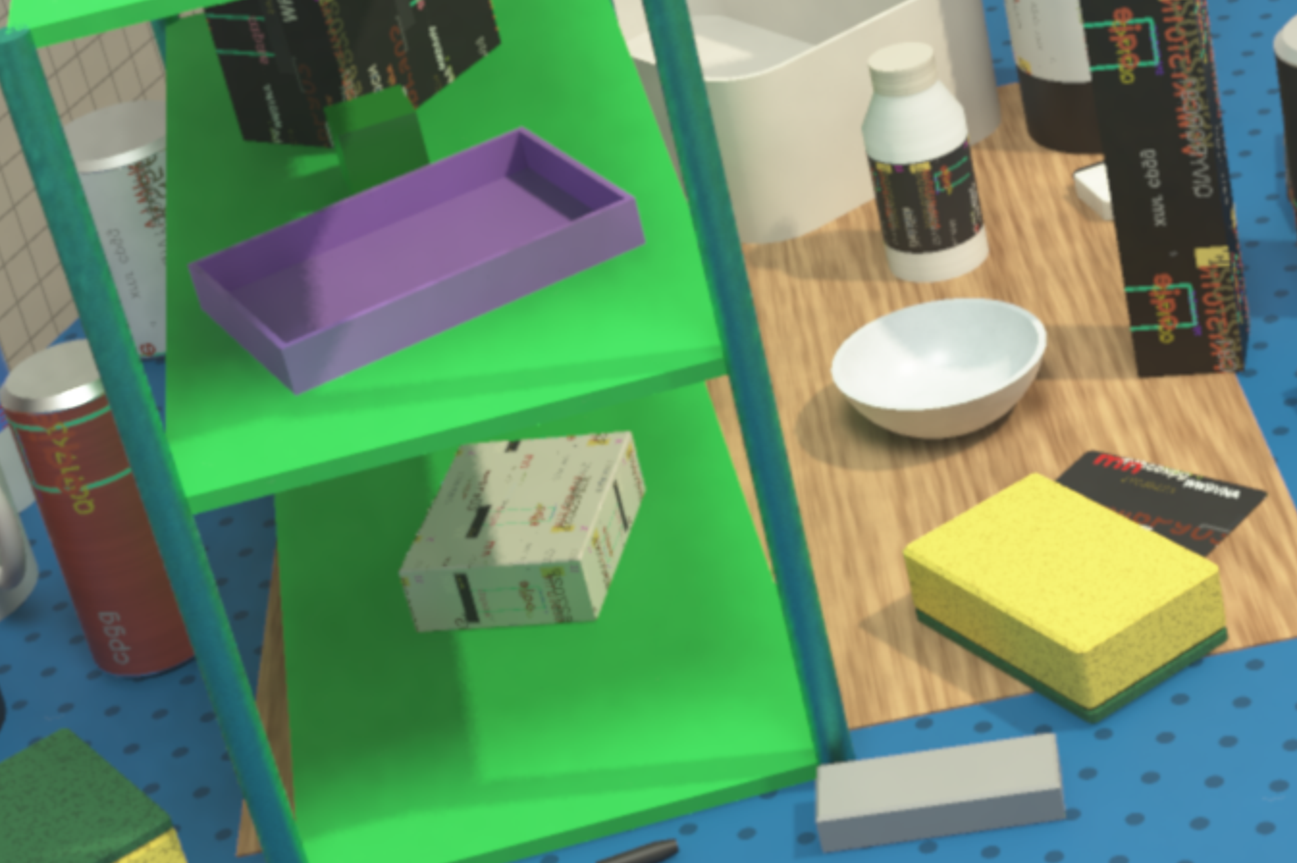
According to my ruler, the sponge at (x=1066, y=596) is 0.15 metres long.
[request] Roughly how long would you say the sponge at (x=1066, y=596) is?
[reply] 0.15 metres
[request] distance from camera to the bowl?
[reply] About 1.8 metres
